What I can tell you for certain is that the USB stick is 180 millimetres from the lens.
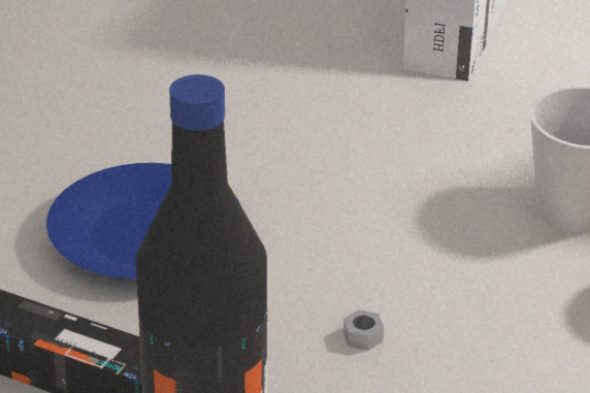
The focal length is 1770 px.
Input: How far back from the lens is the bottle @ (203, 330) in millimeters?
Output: 1005
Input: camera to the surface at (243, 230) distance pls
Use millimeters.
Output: 1000
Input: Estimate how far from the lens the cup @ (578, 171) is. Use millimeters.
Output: 1315
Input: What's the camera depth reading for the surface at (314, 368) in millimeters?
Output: 1227
